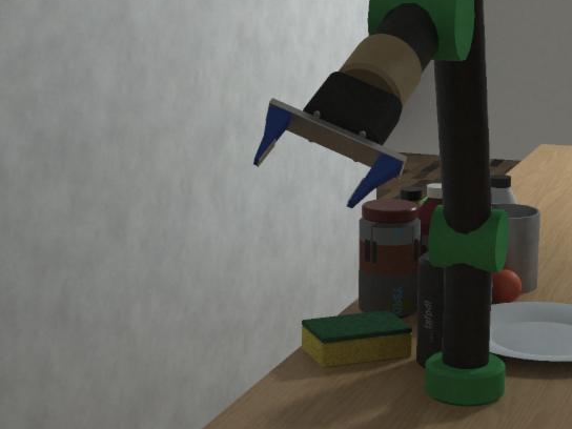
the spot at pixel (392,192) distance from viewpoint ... 554.9 centimeters
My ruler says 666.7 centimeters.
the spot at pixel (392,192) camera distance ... 666.7 centimeters
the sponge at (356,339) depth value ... 172.9 centimeters
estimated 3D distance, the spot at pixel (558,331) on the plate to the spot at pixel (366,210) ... 32.1 centimeters
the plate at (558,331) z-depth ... 184.4 centimeters
